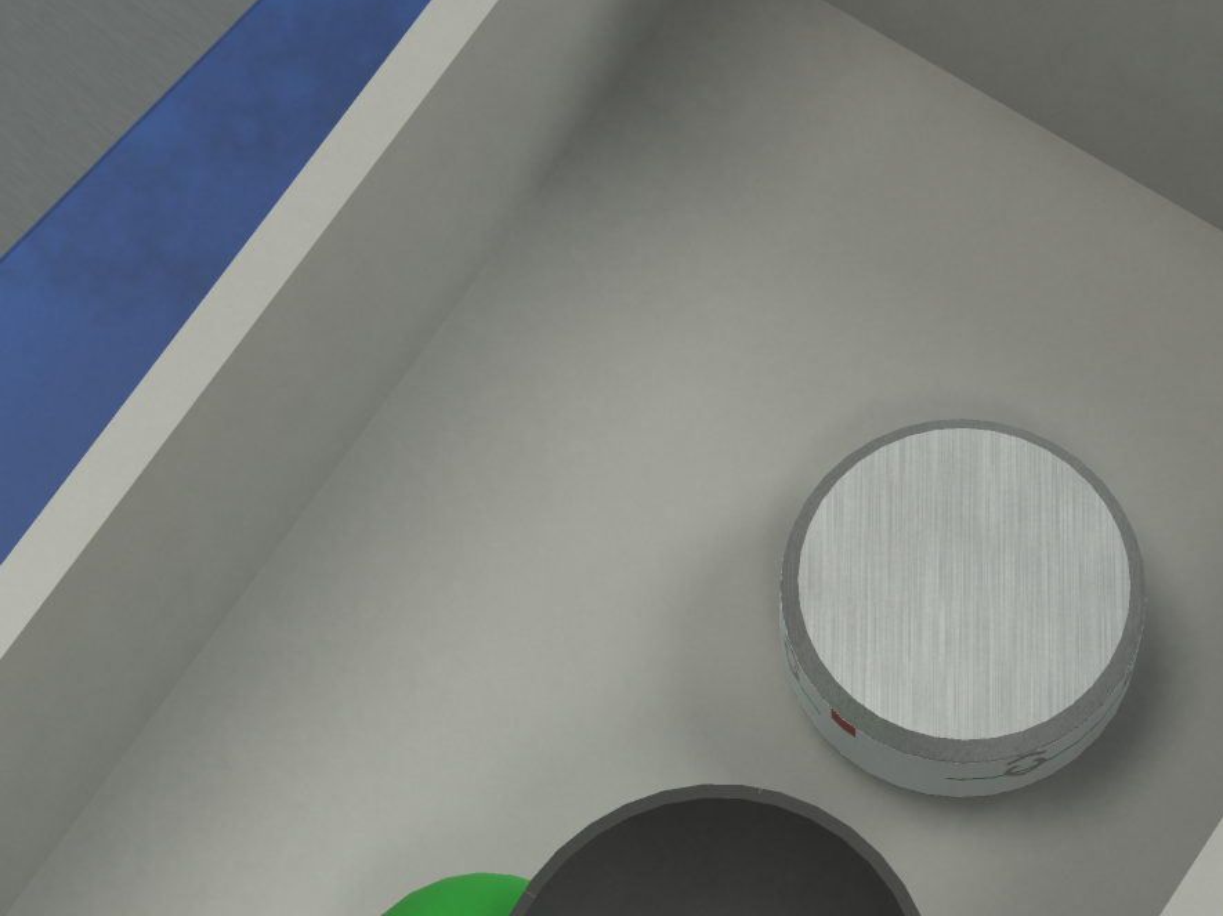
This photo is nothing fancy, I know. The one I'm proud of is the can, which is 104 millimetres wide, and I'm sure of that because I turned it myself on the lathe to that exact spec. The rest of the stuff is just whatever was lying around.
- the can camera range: 1356 millimetres
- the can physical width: 104 millimetres
